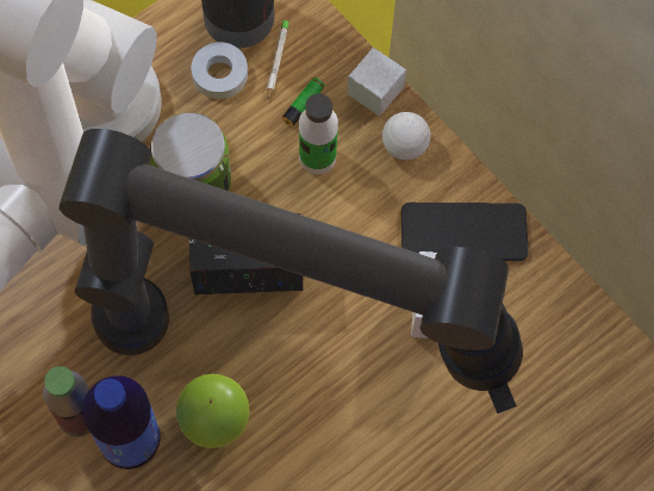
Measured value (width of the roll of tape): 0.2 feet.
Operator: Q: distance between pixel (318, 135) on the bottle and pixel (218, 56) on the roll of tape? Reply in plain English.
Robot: It comes to 0.6 feet.
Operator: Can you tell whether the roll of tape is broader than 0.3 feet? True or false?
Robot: False
